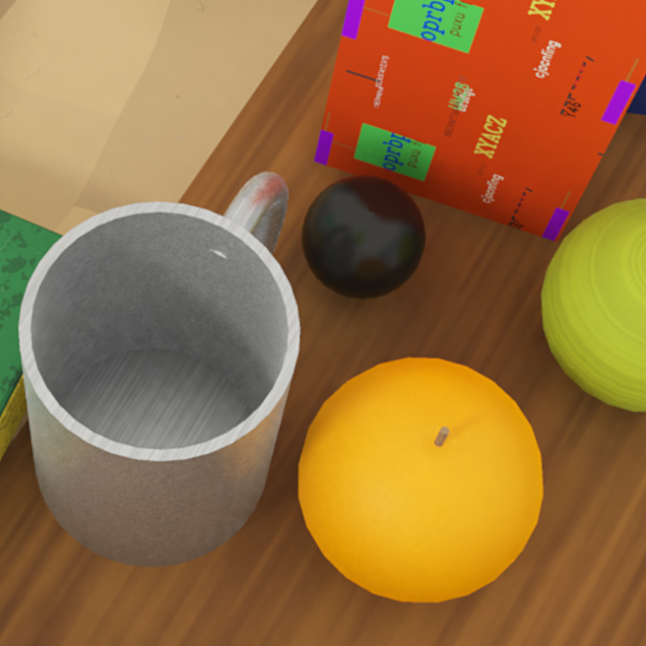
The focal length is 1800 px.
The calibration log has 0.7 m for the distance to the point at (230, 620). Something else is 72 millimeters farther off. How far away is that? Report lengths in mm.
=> It works out to 772 millimeters.
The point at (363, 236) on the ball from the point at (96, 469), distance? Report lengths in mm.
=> It comes to 167 millimeters.
